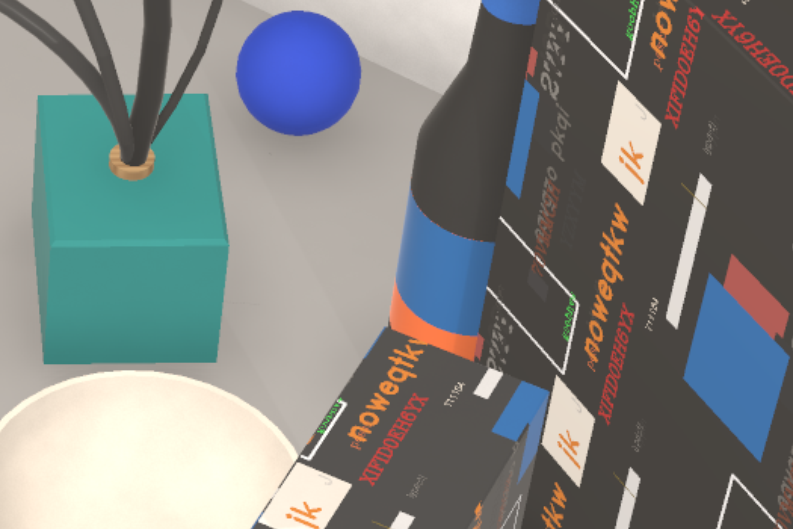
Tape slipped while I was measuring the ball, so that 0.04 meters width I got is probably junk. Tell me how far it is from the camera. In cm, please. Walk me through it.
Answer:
True size ≈ 5.5 cm
Opposite edges: (236, 73), (360, 73)
Size in the image = 360 - 236 = 124 px
Focal length ≈ 3300 px
Depth = focal length · true size / size in the image = 3300 · 5.5 / 124 = 146.4 cm
